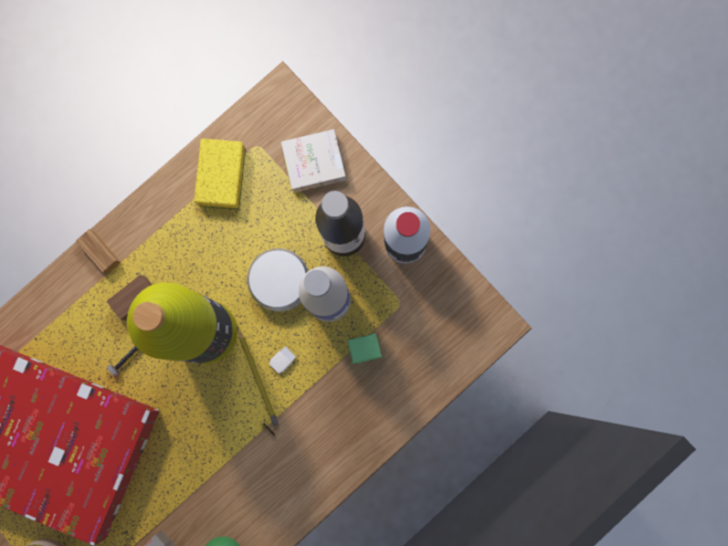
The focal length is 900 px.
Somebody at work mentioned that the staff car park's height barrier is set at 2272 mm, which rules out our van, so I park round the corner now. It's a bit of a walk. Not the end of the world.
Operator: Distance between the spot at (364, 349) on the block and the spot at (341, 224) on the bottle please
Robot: 212 mm
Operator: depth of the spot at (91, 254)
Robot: 1251 mm
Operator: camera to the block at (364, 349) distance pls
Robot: 1221 mm
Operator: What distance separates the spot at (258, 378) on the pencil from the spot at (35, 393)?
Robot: 294 mm
